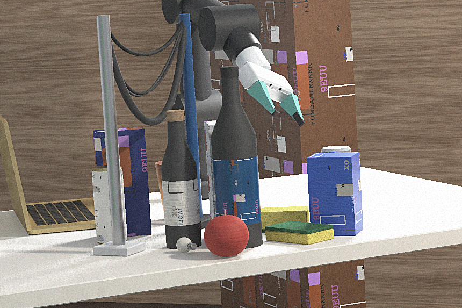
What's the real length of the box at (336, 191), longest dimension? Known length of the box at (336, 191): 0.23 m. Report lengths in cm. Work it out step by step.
True span ~ 23.0 cm, as given
No estimate is needed, so the answer is 23.0 cm.
